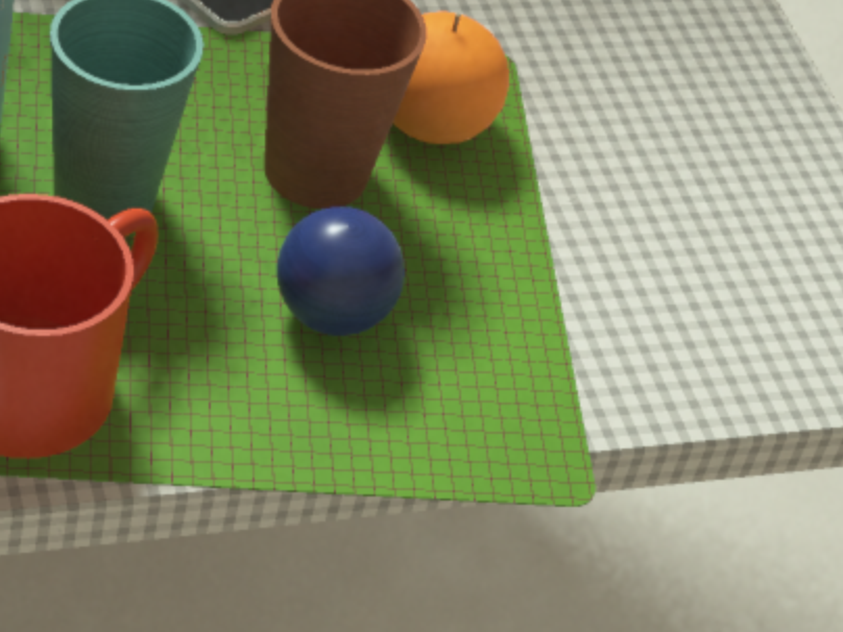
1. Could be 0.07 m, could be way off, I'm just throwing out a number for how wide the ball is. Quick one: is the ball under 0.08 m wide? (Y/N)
Y
